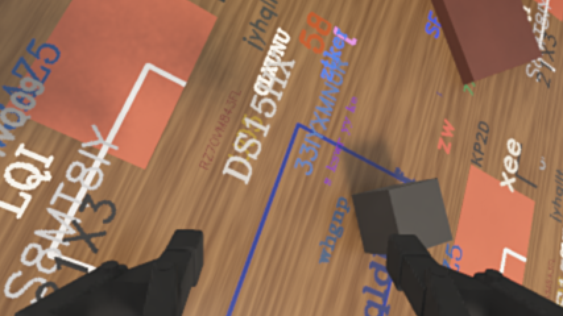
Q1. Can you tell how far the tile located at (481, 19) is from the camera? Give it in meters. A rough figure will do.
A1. I'd estimate 0.32 meters.

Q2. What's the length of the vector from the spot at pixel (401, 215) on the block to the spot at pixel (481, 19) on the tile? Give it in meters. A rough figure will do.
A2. approx 0.19 meters

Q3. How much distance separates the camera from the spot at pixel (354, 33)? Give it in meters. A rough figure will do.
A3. 0.28 meters.

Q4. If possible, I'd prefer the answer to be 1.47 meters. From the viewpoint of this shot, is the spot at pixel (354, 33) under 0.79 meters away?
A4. yes

